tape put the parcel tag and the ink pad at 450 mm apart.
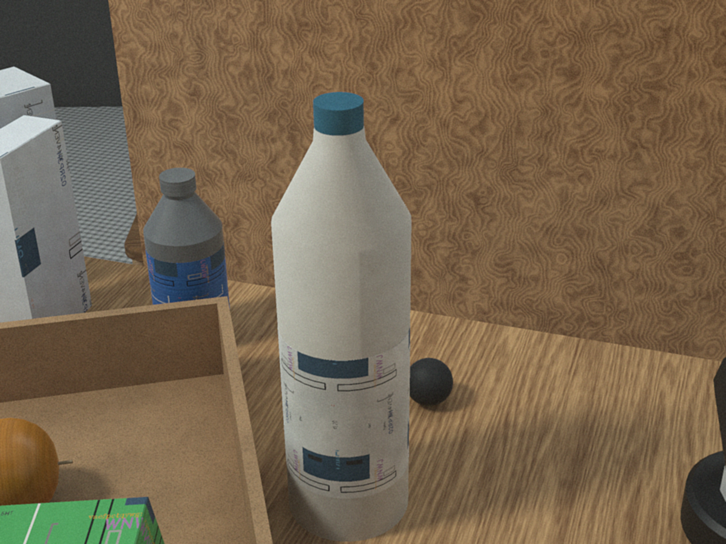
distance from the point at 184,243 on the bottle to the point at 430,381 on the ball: 235 mm.
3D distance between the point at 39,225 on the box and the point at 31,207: 21 mm.
